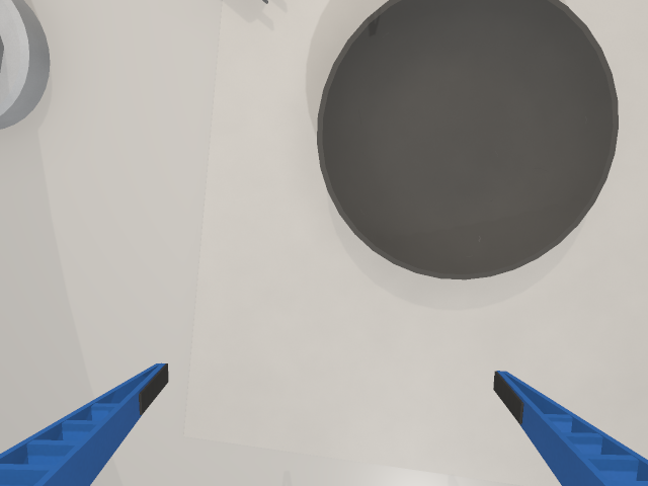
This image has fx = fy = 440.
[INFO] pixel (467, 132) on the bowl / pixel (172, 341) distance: 231 mm
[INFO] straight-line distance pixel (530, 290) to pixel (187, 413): 241 mm
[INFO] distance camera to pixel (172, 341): 292 mm
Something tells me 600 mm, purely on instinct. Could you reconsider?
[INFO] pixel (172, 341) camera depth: 292 mm
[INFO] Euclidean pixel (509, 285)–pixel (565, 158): 82 mm
